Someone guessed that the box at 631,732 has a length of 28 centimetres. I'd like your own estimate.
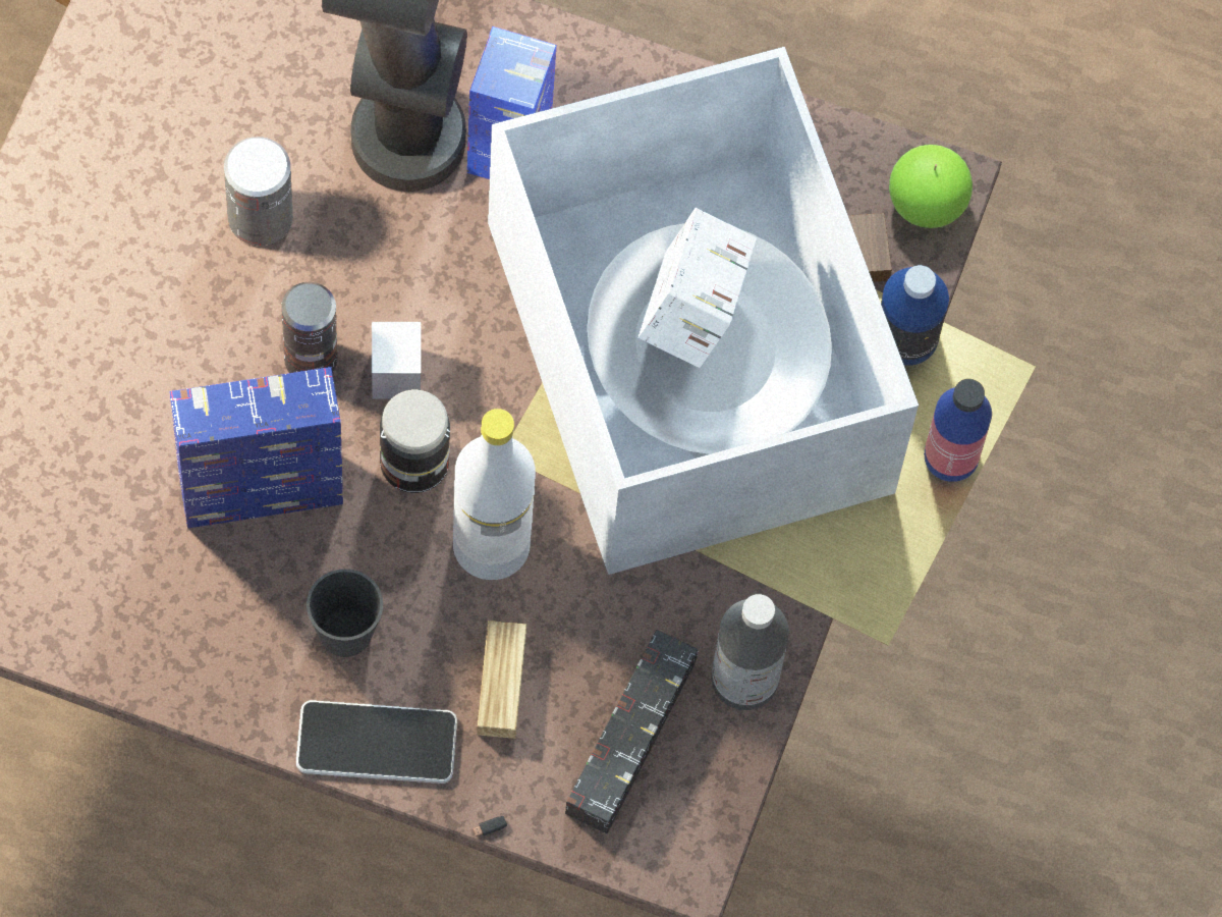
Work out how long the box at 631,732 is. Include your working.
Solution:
Depth ≈ 449.5 cm
Edges: (584, 822), (678, 640)
Apparent span = √((678 - 584)² + (822 - 640)²) = 205 px
Focal length ≈ 4660 px
Physical span = depth × apparent span / focal length = 449.5 × 205 / 4660 = 19.8 cm
